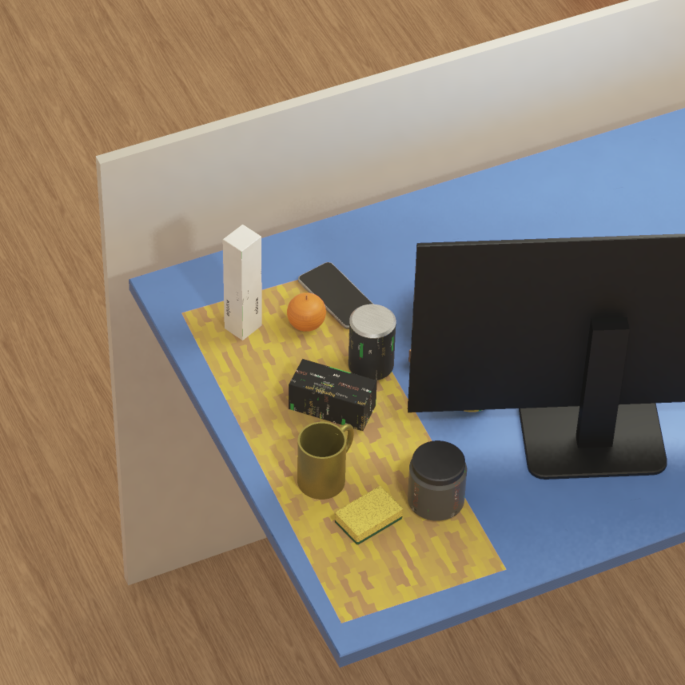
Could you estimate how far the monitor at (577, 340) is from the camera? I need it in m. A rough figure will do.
4
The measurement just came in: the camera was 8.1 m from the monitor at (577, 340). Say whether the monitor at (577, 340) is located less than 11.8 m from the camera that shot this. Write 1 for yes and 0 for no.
1
